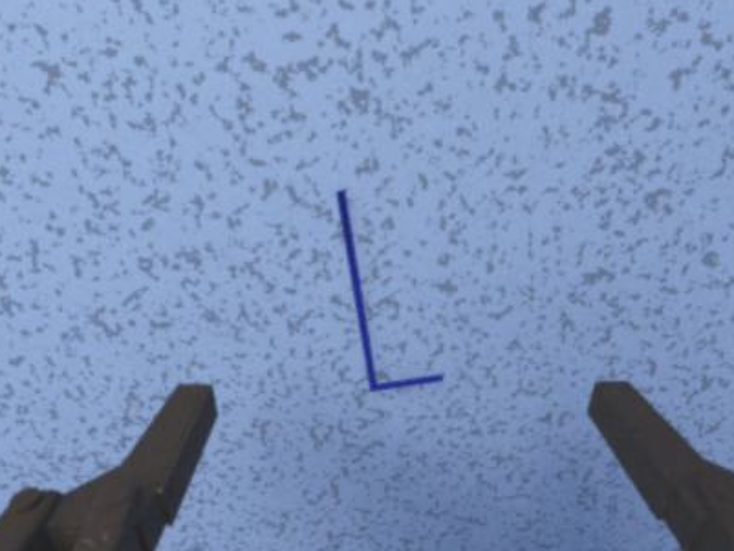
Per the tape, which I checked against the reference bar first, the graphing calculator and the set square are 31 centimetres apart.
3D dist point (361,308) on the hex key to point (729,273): 13 centimetres.
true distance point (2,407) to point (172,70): 14 centimetres.
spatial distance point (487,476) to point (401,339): 8 centimetres.
